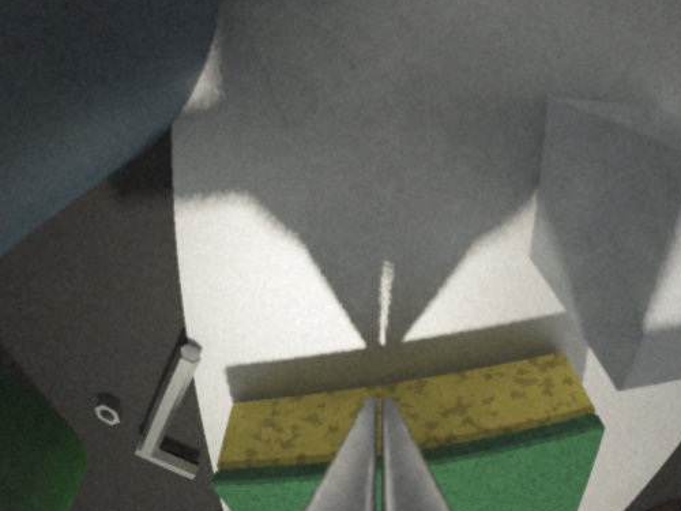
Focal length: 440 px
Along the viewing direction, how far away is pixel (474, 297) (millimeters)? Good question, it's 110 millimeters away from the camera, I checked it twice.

110 millimeters

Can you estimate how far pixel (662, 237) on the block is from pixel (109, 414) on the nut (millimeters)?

166 millimeters

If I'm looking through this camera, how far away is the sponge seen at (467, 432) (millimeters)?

100 millimeters

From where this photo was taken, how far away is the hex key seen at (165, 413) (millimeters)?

125 millimeters

